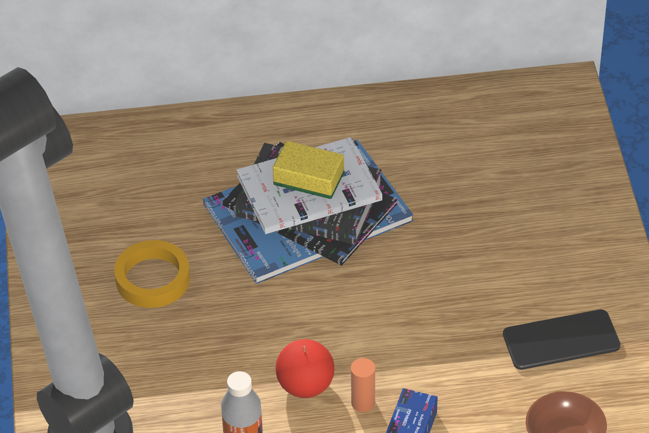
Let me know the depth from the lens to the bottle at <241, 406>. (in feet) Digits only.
9.1

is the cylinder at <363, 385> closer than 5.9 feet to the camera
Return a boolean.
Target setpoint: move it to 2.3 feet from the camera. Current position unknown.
false

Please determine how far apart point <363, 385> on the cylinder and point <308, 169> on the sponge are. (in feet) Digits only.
1.2

